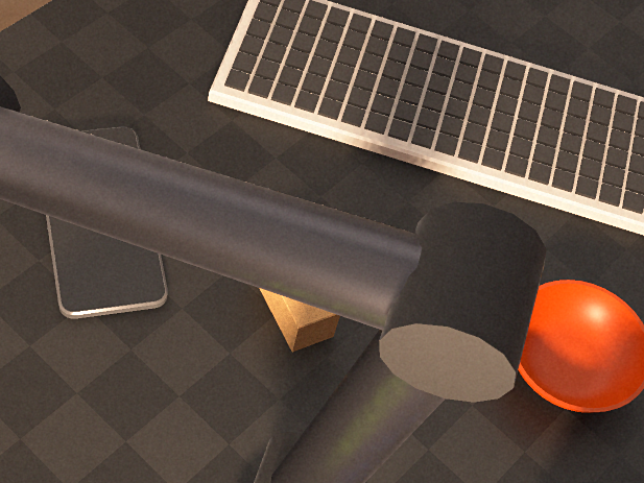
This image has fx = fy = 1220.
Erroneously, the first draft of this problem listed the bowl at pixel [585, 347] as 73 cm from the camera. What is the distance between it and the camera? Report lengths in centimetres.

88.3

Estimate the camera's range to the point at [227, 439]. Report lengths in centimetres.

81

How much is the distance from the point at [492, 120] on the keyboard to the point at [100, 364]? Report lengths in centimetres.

36.8

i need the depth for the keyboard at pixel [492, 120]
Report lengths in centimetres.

97.2

